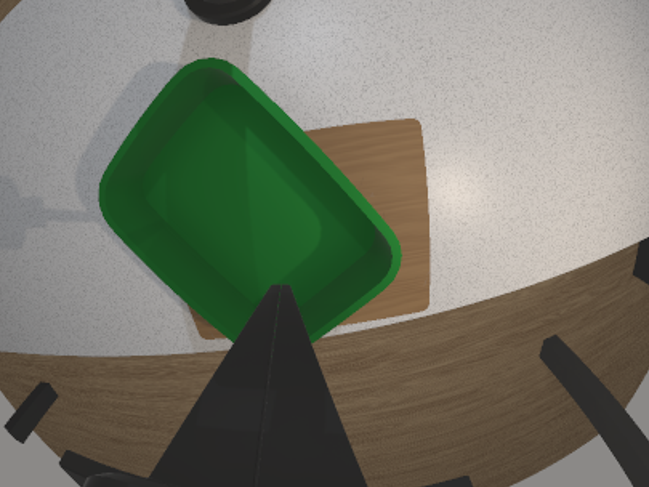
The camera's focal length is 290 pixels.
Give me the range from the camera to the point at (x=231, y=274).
It's roughly 291 mm from the lens.
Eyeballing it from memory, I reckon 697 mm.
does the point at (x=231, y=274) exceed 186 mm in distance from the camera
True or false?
True
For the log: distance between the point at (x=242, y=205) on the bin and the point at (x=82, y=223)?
They're about 217 mm apart.
